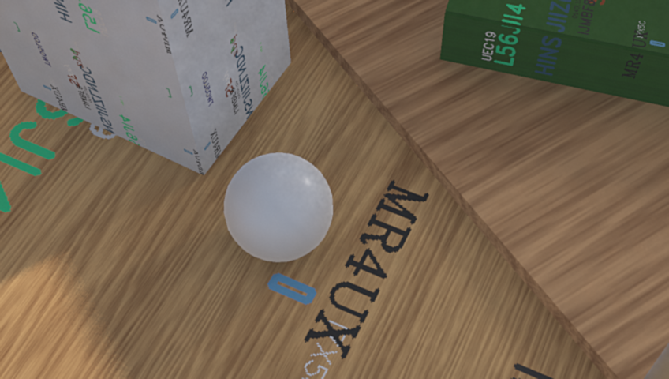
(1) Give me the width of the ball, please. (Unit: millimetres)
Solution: approx. 38 millimeters
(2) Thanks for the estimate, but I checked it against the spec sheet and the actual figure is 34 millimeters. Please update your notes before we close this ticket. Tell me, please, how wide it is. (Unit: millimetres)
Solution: 34 millimeters
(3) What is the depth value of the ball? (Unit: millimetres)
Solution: approx. 263 millimeters
